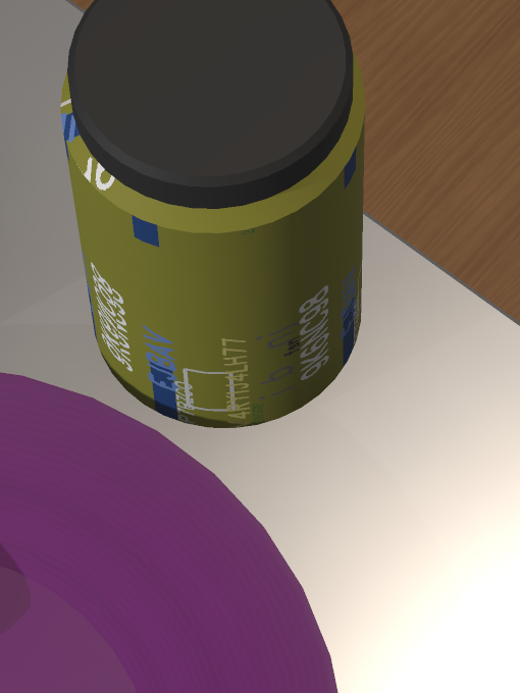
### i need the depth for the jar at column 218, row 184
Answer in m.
The depth at the jar at column 218, row 184 is 0.733 meters.

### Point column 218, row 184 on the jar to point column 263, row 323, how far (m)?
Between point column 218, row 184 on the jar and point column 263, row 323, the distance is 0.073 meters.

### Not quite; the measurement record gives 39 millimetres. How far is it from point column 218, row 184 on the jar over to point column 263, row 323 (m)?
Measured point to point, point column 218, row 184 on the jar and point column 263, row 323 are 0.039 meters apart.

